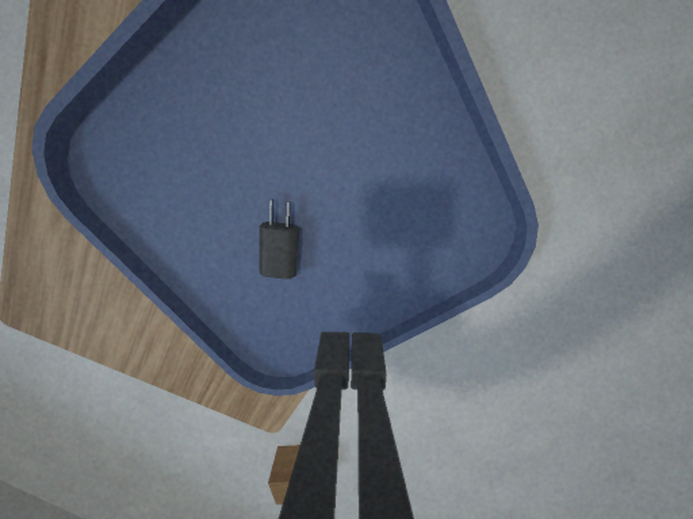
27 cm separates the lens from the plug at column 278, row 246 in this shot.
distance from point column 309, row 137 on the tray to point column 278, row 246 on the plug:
11 cm
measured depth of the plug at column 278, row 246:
27 cm
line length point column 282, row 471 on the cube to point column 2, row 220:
45 cm
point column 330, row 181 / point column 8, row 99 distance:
31 cm
